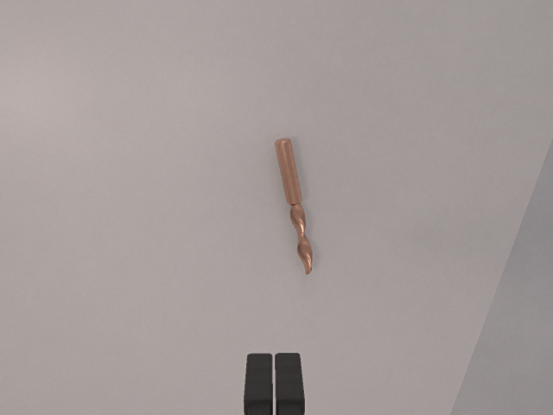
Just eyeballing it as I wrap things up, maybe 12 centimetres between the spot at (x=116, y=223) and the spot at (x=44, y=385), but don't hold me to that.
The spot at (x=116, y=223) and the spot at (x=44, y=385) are 14.2 centimetres apart.
